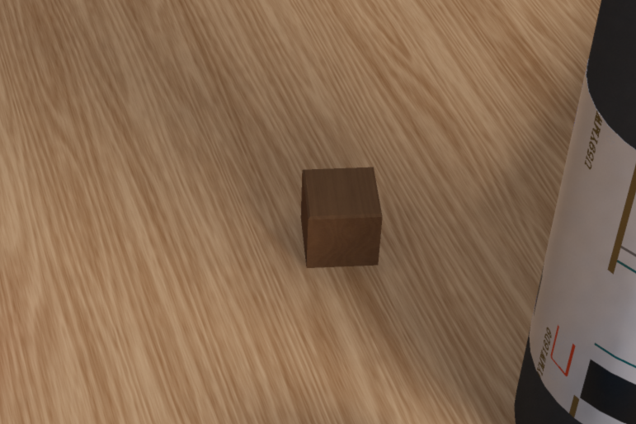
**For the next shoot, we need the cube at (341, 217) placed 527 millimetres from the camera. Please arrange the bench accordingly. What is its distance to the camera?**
509 millimetres

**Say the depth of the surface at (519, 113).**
605 millimetres

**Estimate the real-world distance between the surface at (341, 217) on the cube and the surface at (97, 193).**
116 millimetres

